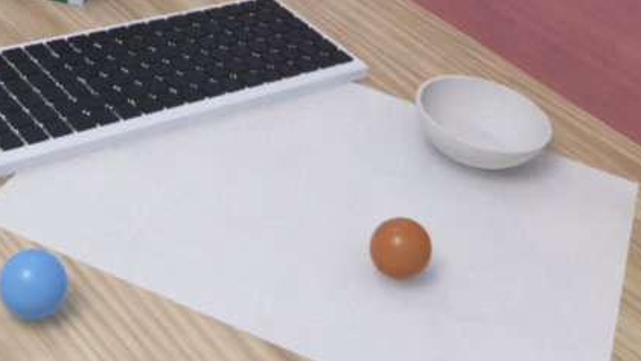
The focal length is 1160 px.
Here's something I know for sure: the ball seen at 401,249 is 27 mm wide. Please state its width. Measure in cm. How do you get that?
Real size = 2.7 cm (as stated)
So the width is 2.7 cm.
